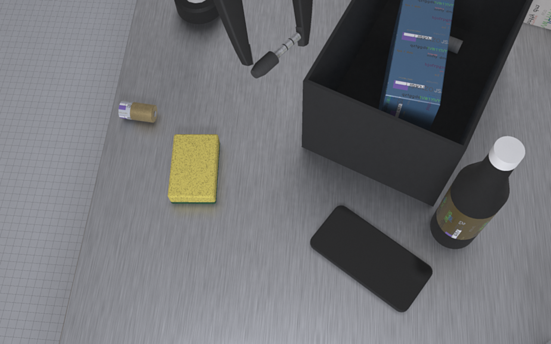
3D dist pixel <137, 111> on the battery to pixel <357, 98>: 12.6 in
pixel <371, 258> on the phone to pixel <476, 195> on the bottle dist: 7.1 in
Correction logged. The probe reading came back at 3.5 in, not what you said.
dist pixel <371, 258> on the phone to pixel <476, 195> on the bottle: 3.5 in
